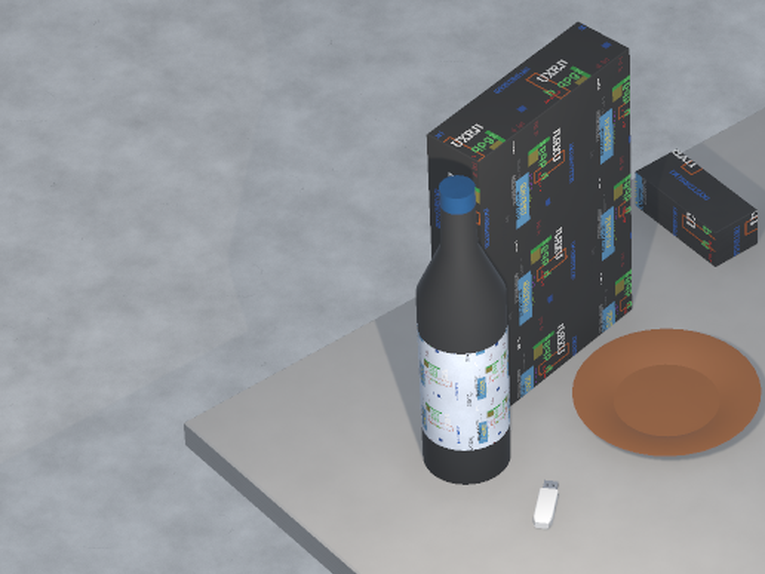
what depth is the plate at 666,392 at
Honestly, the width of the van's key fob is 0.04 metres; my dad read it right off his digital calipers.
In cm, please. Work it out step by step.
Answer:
Real size ≈ 16.2 cm
Edges: (573, 393), (759, 393)
Size in pixels = 759 - 573 = 186 px
Focal length ≈ 5690 px
Distance from the camera = focal length * real size / size in pixels = 5690 * 16.2 / 186 = 495.6 cm
